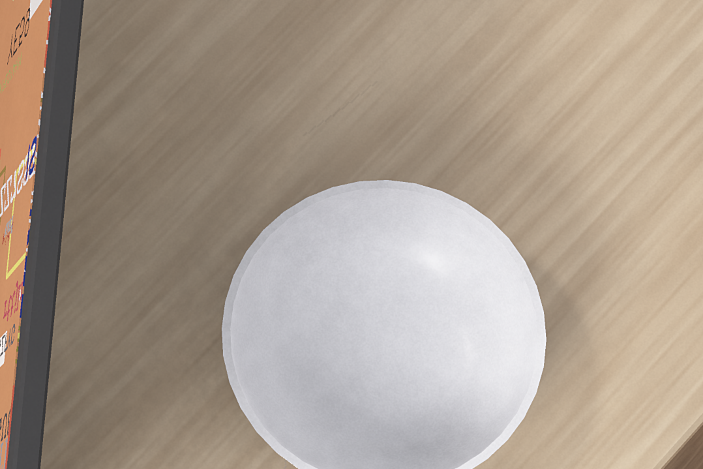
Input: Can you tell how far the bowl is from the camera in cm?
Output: 99.9
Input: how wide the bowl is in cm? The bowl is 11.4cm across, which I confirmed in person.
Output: 11.4
